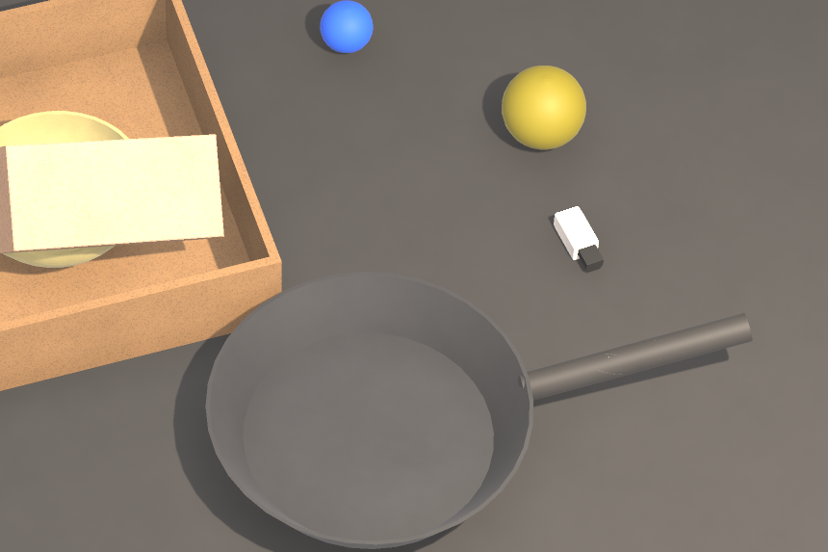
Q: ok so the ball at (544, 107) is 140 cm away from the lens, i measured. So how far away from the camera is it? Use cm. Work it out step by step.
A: Depth ≈ 140.0 cm (given)
There's nothing to calculate: the depth is 140.0 cm.
